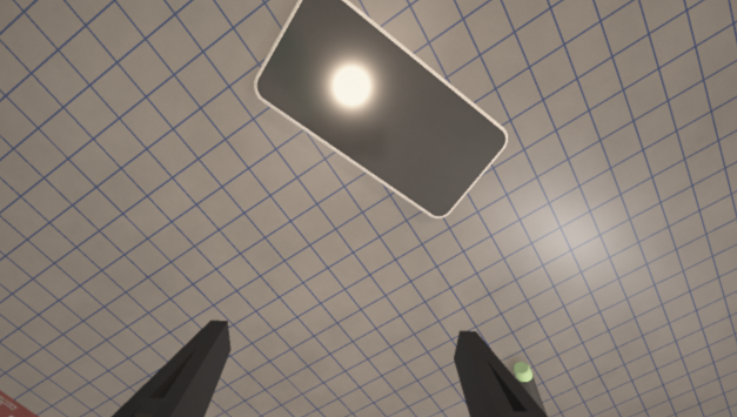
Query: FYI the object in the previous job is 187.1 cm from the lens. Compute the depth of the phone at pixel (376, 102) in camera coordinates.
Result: 20.6 cm.
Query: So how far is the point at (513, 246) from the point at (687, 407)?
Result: 25.6 cm.
